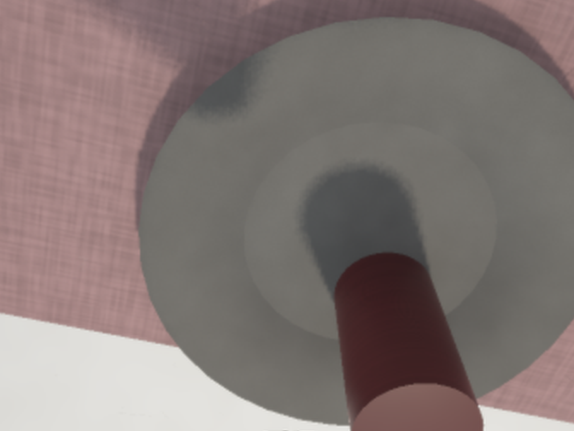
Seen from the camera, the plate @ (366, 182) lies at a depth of 23.5 cm.
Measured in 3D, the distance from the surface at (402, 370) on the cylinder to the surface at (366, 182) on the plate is 7.6 cm.
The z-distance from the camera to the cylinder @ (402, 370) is 18.9 cm.
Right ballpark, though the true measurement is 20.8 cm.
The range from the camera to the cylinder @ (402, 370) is 20.8 cm.
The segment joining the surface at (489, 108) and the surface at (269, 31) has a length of 8.8 cm.
